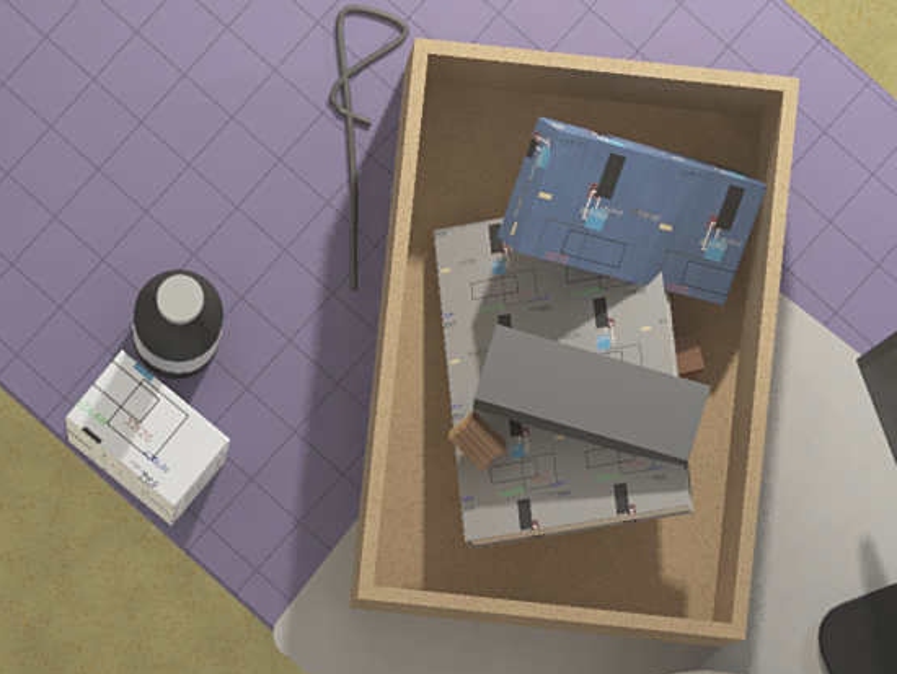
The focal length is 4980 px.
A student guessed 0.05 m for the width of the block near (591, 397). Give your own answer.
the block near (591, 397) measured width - 0.06 m
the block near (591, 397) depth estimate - 3.34 m
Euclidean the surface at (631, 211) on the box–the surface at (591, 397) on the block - 0.13 m
